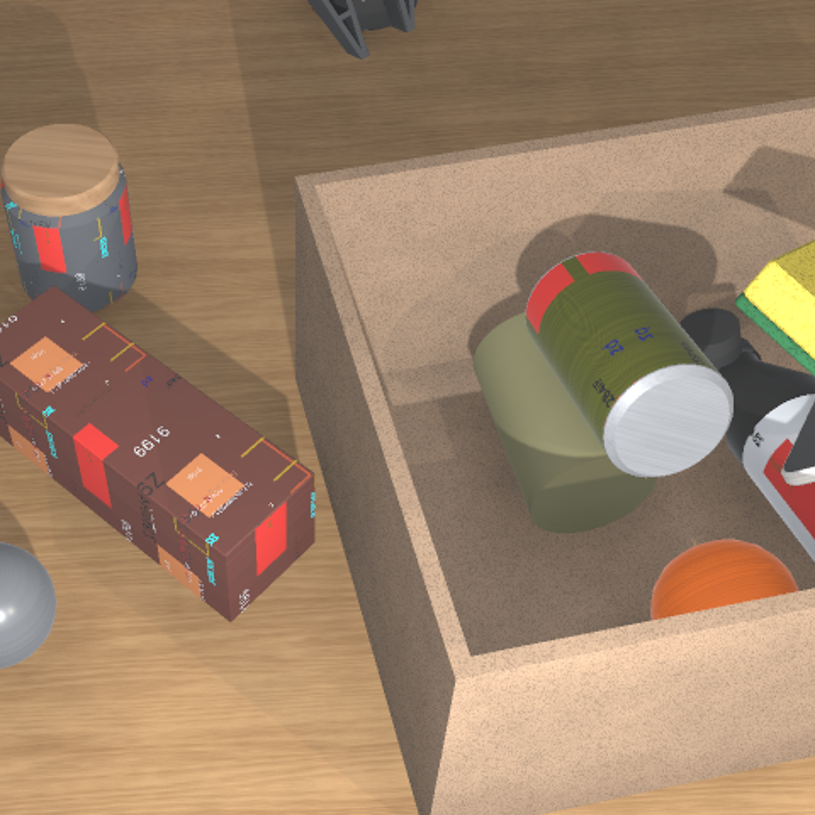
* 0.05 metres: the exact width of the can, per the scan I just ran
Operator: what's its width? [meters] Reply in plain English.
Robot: 0.05 metres
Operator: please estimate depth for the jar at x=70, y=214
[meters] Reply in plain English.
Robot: Depth: 0.66 metres.
